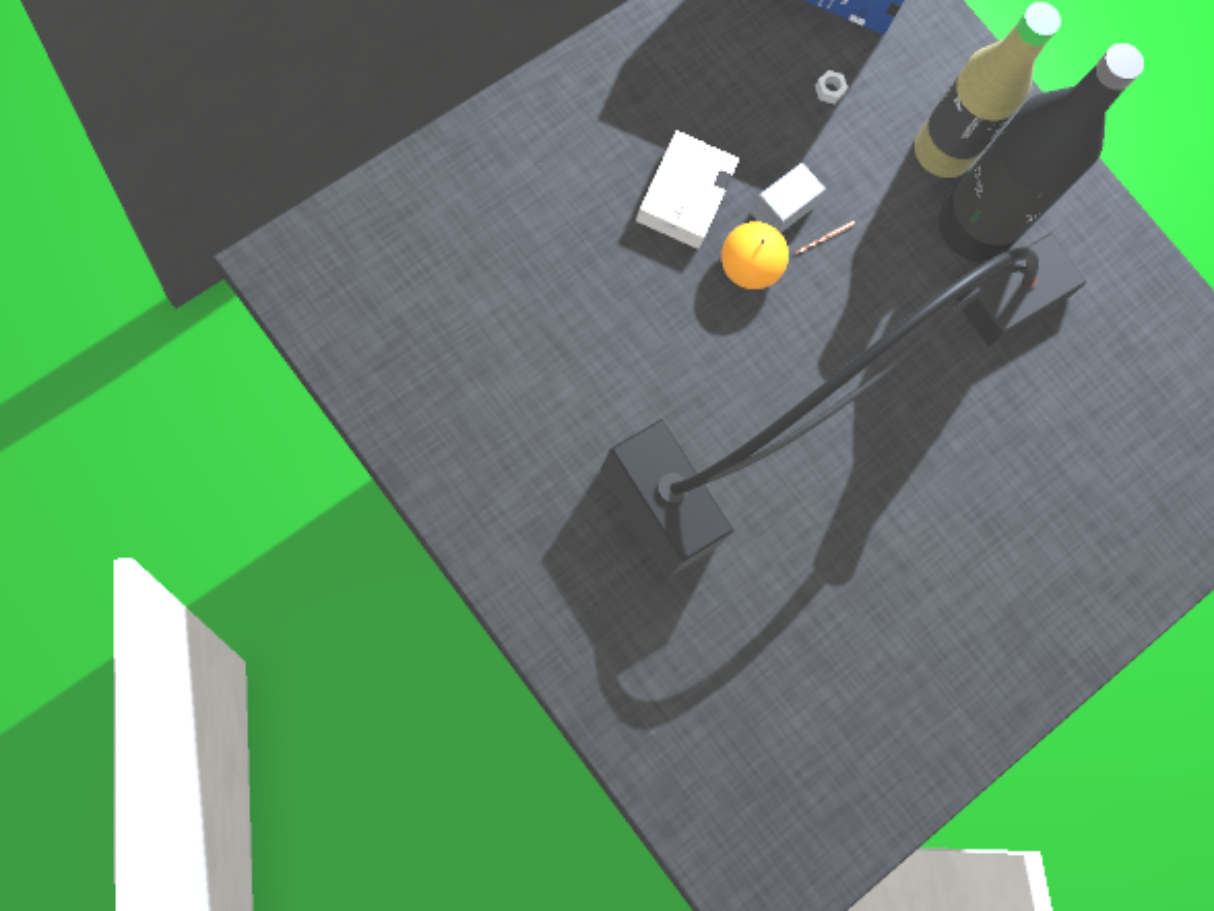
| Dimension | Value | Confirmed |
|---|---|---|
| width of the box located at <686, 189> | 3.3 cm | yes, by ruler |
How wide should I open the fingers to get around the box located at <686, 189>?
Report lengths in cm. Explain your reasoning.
Physical span ≈ 3.3 cm (as stated)
So the width is 3.3 cm.
